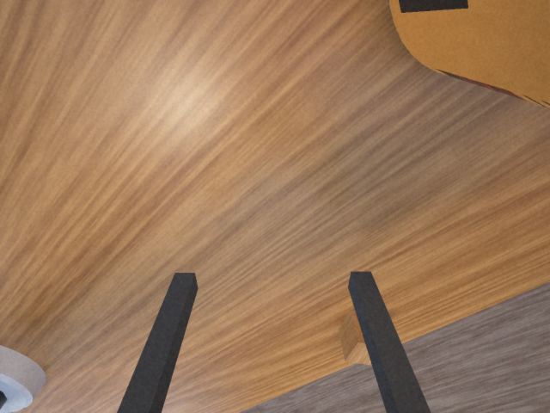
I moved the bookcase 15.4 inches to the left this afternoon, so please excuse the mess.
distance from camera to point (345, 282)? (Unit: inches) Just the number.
7.1

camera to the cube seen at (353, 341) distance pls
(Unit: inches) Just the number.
7.2

